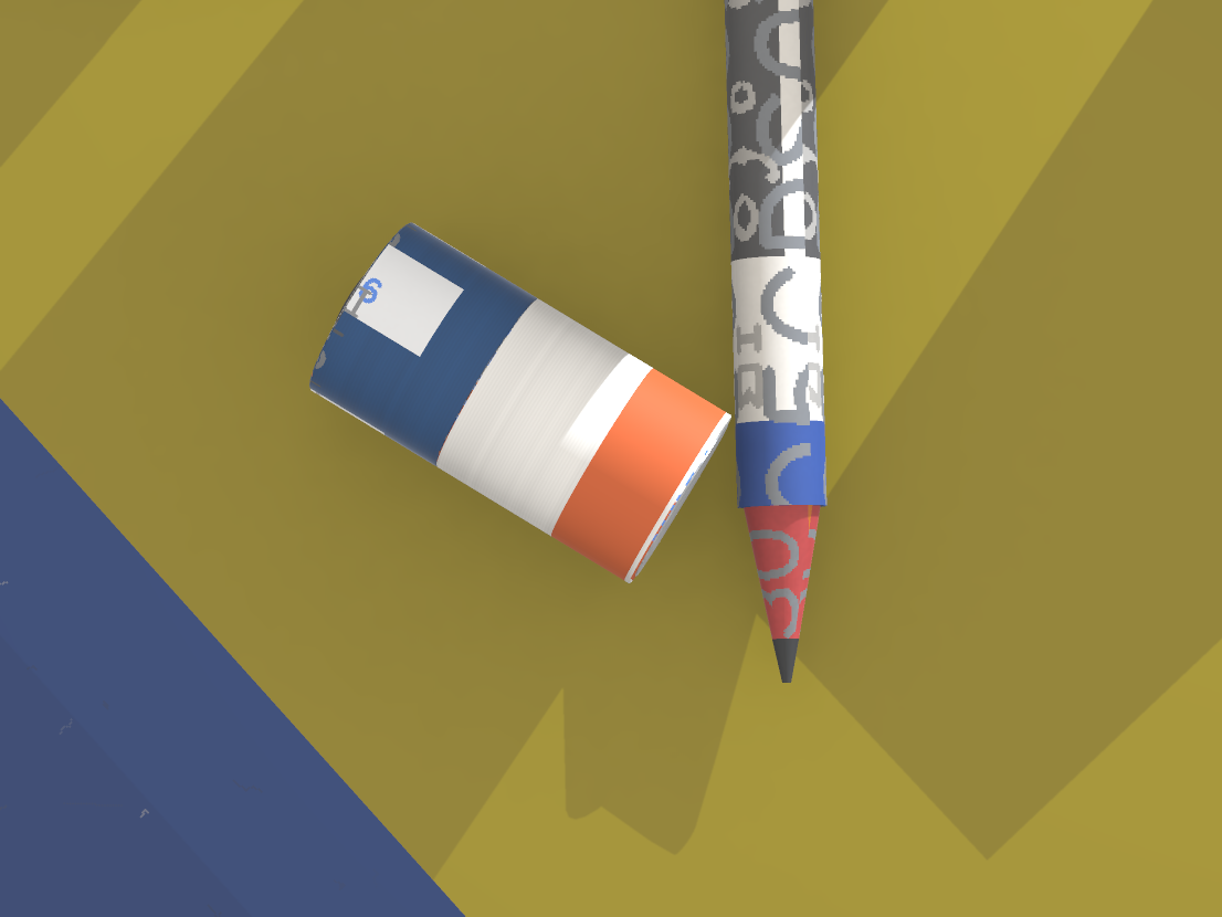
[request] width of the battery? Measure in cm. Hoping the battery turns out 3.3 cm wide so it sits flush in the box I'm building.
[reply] about 2.5 cm
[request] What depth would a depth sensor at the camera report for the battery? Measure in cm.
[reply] about 43.4 cm
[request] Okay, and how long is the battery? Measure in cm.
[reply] about 5 cm
